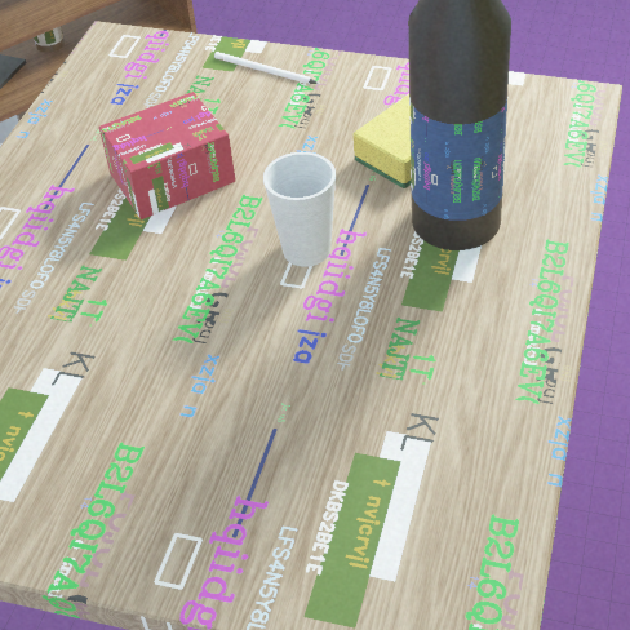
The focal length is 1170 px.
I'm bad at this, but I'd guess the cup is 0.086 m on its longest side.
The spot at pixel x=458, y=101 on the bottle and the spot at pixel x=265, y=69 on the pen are 0.396 m apart.
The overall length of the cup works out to 0.106 m.
